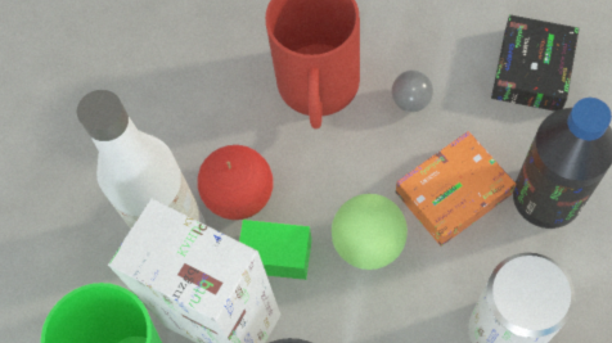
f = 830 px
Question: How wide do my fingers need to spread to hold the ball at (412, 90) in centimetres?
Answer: 3.7 cm

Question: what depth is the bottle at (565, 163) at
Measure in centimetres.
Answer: 65.5 cm

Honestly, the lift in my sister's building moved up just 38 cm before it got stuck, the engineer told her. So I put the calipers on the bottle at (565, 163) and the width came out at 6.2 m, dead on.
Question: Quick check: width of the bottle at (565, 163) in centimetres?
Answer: Roughly 6.2 cm. The 6.2 m figure must have the wrong number or unit.

